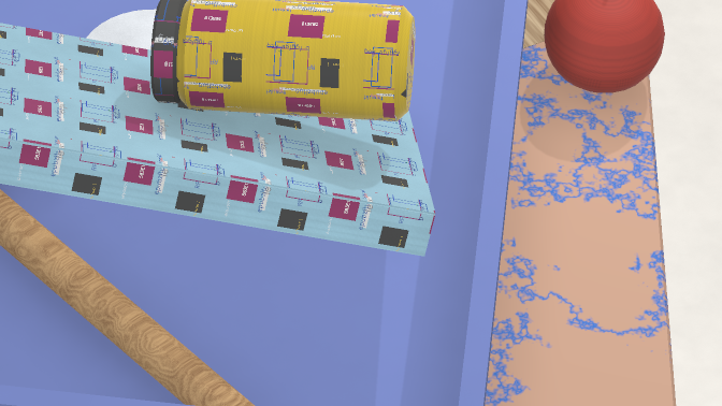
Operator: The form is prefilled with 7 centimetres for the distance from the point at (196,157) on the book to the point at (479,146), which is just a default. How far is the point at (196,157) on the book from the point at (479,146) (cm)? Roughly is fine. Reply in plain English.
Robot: It comes to 23 centimetres.
